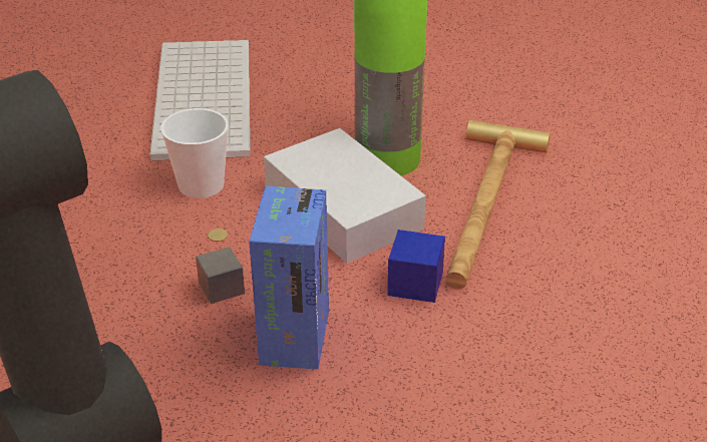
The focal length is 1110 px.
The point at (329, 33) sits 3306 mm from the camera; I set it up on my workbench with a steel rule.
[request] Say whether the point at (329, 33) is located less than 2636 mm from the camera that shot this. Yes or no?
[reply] No
